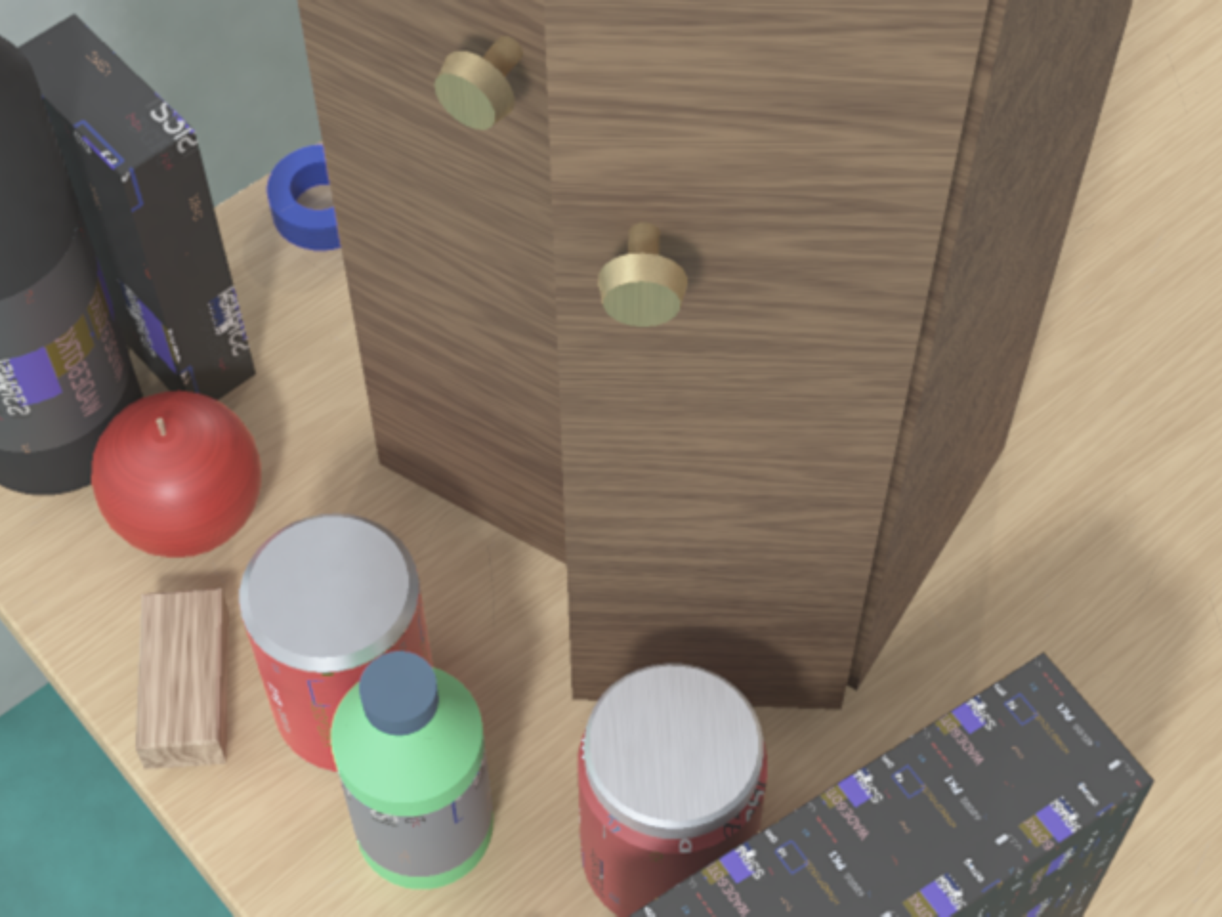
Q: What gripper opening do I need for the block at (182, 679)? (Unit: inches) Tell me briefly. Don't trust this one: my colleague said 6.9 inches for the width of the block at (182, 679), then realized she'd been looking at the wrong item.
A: It measures about 1.5 inches.
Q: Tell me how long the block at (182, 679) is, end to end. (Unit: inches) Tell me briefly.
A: Probably 3.1 inches.
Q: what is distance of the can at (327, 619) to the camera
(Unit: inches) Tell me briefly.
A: 34.5 inches or so.
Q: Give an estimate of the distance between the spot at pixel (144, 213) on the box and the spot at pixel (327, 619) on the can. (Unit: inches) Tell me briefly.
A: Close to 7.8 inches.
